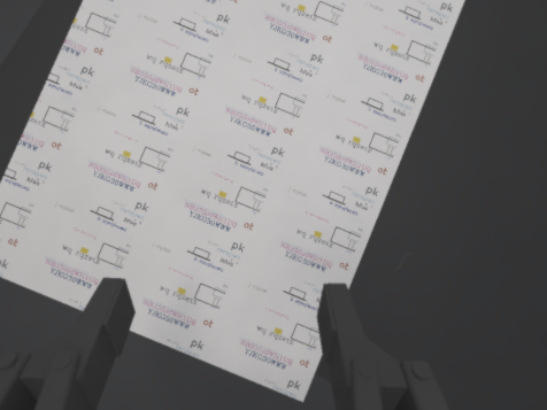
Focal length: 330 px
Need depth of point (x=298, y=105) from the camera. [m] approximately 0.196 m
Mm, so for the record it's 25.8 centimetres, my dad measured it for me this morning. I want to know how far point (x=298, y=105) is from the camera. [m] 0.258 m
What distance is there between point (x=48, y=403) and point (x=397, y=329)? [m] approximately 0.235 m
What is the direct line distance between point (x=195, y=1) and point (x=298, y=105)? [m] approximately 0.114 m
